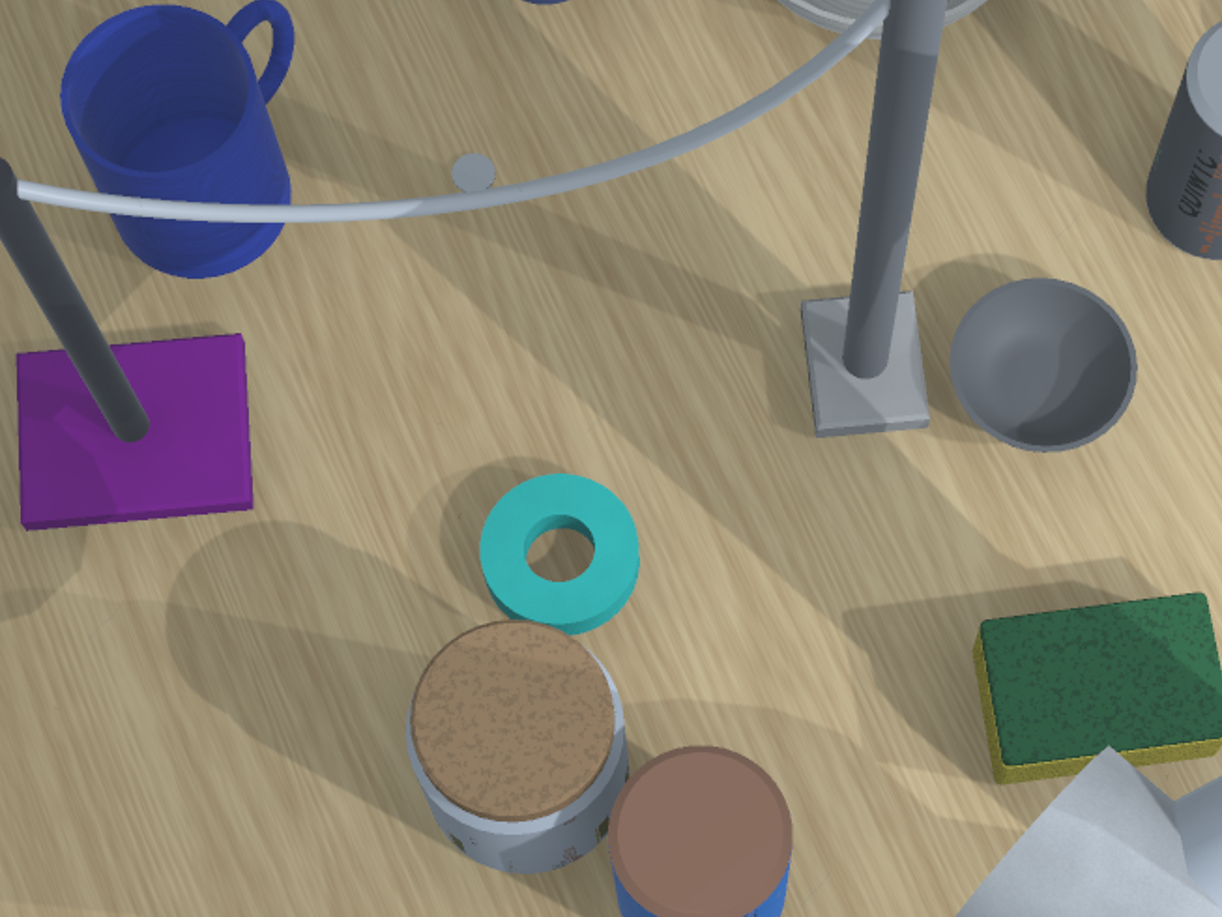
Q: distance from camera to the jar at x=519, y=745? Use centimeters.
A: 107.7
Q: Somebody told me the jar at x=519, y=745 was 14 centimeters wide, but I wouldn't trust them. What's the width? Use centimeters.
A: 8.7
